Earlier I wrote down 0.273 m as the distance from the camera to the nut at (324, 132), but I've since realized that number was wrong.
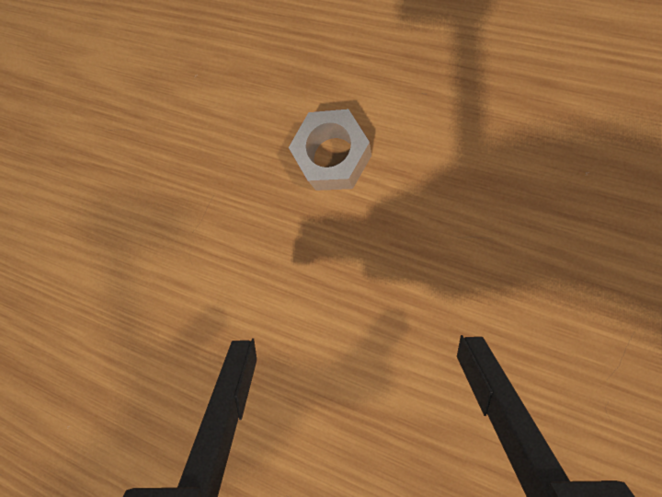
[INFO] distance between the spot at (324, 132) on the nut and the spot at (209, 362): 0.152 m
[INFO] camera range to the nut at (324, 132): 0.197 m
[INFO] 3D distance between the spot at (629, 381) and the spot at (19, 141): 0.405 m
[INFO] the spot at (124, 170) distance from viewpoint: 0.231 m
